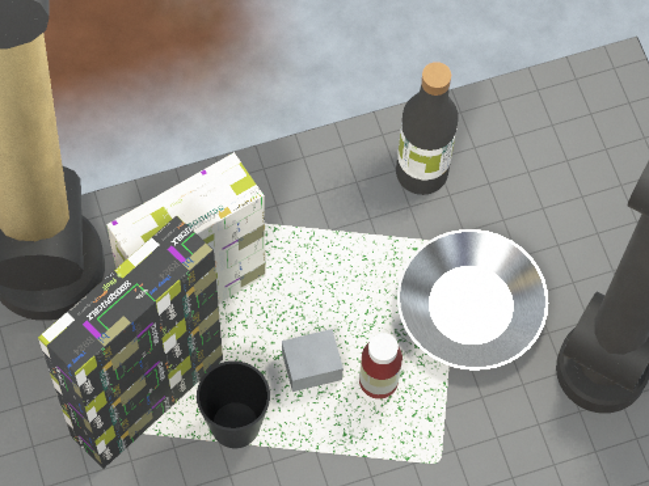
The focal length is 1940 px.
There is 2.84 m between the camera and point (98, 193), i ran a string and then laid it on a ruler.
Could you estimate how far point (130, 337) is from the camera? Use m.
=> 2.37 m.
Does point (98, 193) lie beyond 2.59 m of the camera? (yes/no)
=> Yes.
